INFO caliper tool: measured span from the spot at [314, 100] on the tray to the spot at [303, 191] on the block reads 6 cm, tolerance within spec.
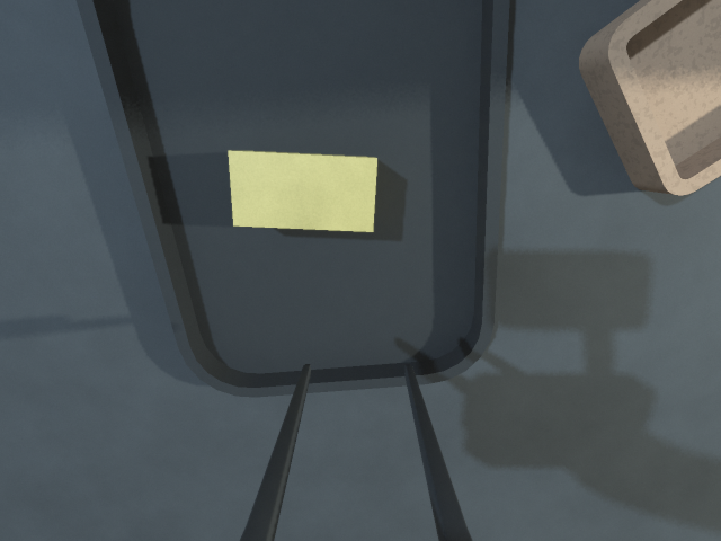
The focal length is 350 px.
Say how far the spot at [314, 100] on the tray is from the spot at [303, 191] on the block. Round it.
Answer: 6 cm
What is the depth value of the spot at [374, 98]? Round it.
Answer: 20 cm
